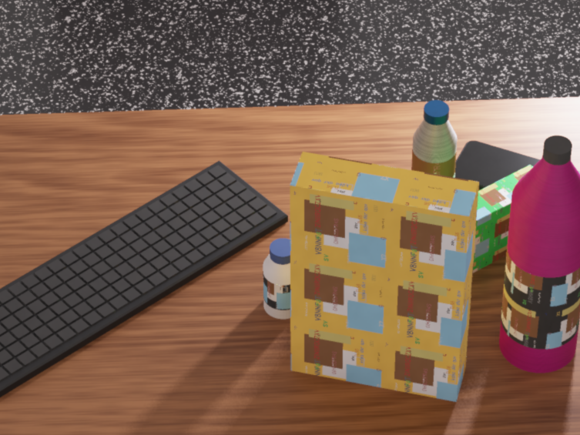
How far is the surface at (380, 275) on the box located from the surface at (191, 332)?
About 0.29m

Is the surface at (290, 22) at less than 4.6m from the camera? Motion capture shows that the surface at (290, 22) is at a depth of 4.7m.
No

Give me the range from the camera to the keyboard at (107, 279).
About 2.87m

